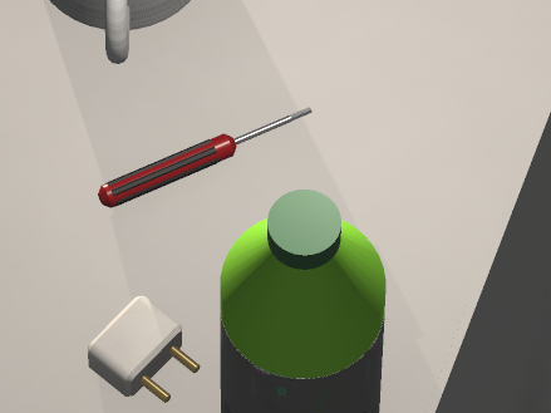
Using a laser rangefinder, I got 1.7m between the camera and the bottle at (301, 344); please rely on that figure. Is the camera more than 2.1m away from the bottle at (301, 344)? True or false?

false

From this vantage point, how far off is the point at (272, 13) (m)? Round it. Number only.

1.9

